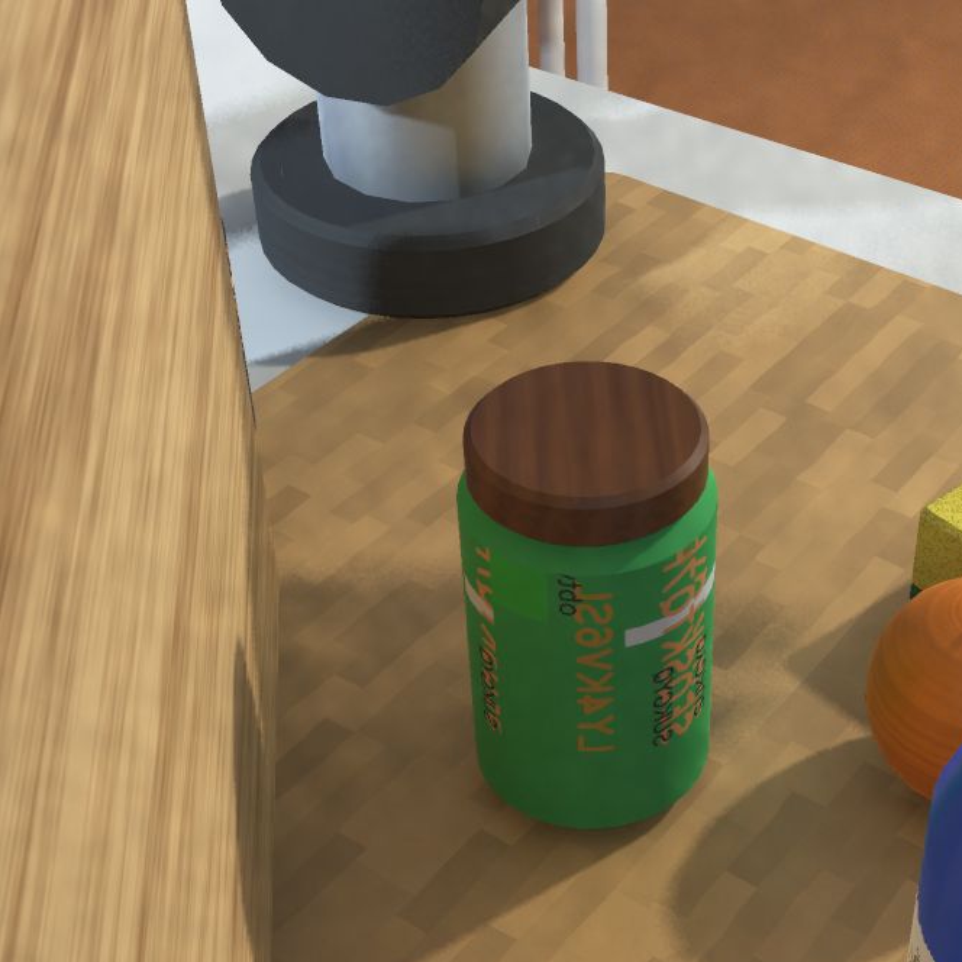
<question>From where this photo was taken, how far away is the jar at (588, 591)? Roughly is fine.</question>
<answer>44cm</answer>
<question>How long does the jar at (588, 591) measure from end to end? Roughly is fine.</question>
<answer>12cm</answer>
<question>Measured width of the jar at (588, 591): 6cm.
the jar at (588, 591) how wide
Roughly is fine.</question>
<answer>6cm</answer>
